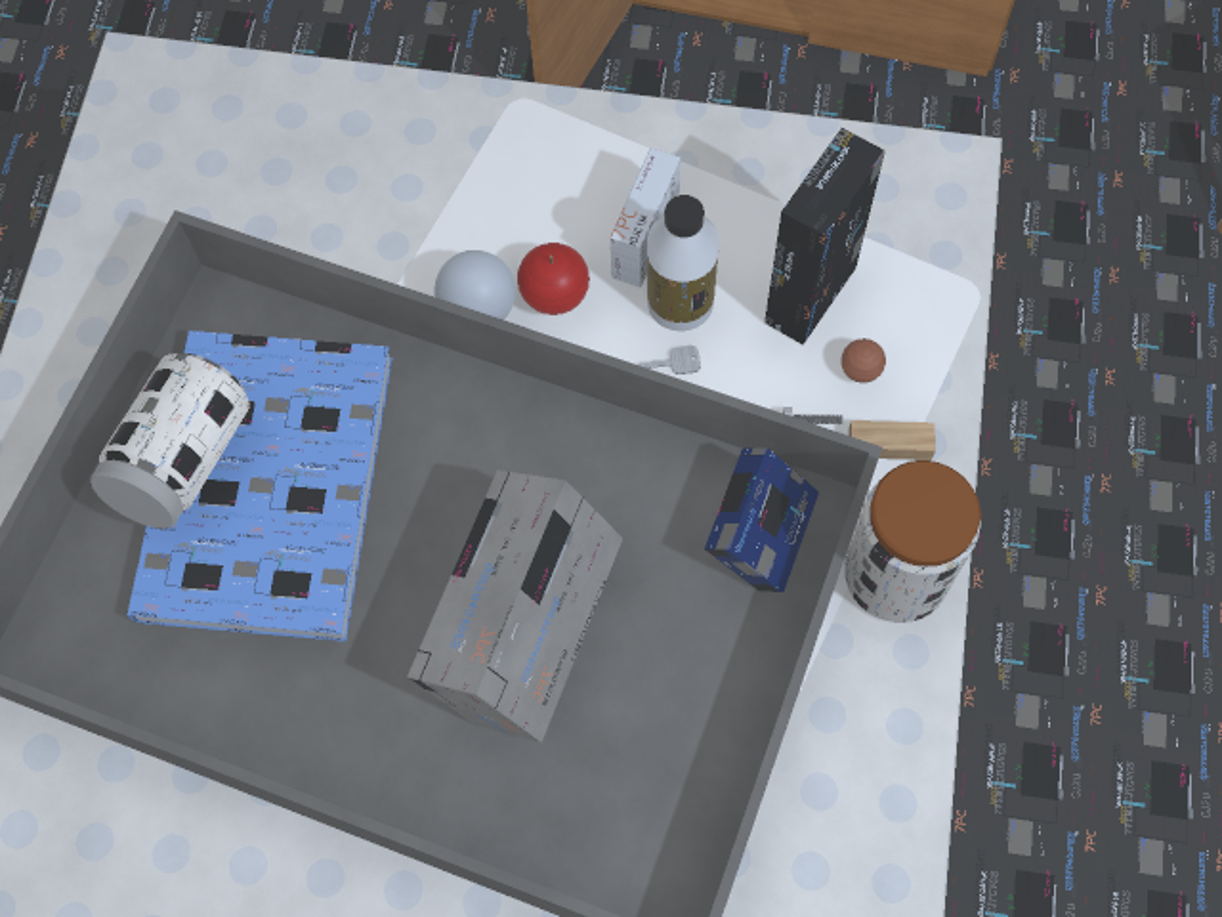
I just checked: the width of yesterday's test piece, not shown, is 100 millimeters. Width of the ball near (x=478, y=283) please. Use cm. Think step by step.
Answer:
Distance ~ 130.2 cm
Edge pixels: (442, 268), (514, 292)
Size in the image = sqrt((514 - 442)**2 + (292 - 268)**2) = 76 px
Focal length ~ 1610 px
Real size = distance * size in the image / focal length = 130.2 * 76 / 1610 = 6.1 cm
